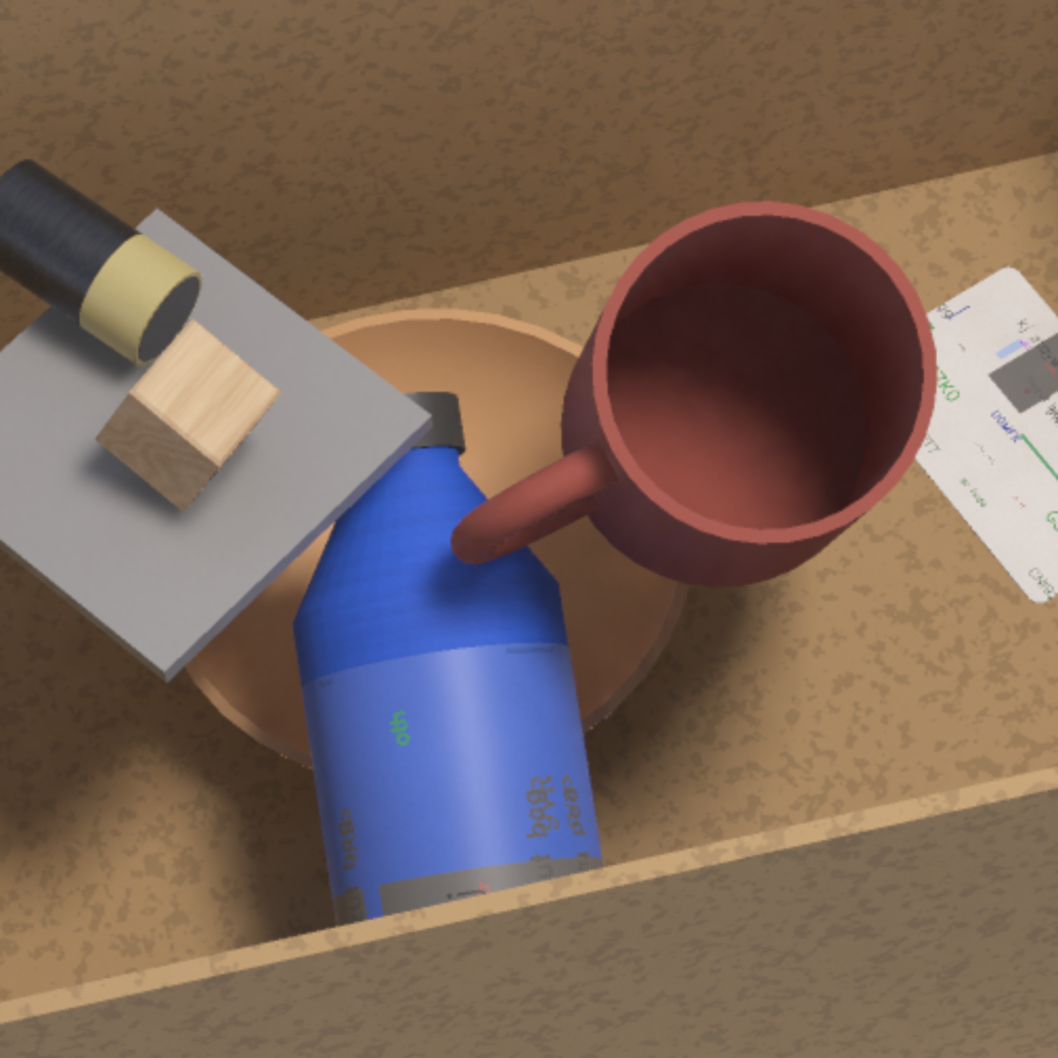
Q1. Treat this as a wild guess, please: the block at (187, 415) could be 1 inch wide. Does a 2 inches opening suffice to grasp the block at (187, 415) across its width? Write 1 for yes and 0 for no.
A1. 1

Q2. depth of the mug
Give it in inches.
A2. 42.2 inches

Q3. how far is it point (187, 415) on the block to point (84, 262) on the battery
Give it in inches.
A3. 2.1 inches

